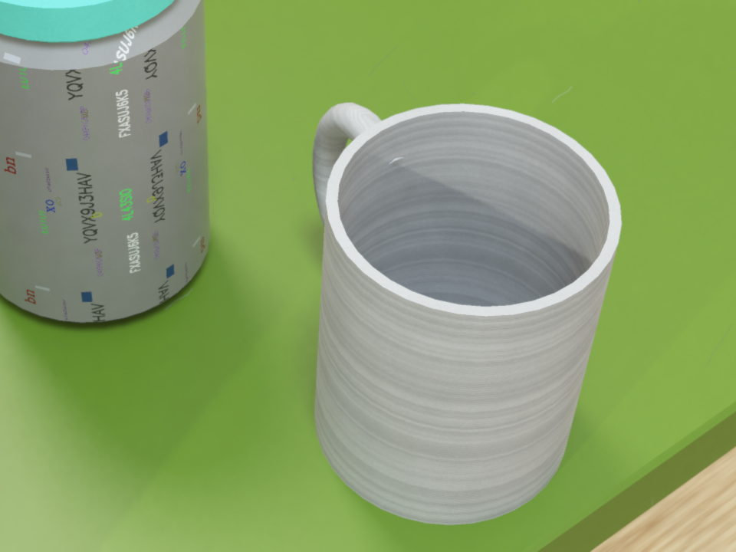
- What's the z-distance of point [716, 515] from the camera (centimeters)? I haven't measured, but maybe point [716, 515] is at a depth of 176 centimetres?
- Relative to the camera, point [716, 515] sits at a depth of 145.6 centimetres.
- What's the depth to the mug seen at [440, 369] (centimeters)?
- The camera sees the mug seen at [440, 369] at a depth of 40.5 centimetres.
